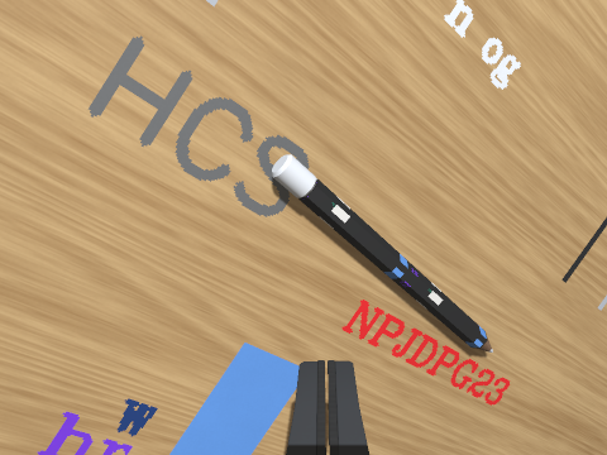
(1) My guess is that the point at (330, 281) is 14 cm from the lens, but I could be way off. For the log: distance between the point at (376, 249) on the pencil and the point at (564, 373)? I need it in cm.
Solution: 13 cm
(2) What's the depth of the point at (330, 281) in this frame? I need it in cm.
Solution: 17 cm
